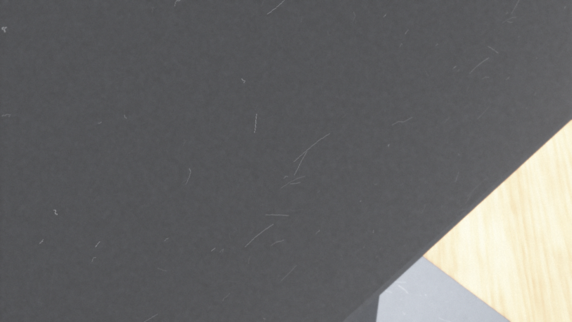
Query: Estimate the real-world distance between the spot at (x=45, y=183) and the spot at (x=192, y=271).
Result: roughly 9.3 cm
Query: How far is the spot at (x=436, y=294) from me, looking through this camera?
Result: roughly 55.7 cm
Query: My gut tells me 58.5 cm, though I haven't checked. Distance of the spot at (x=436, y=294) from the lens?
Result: roughly 55.7 cm
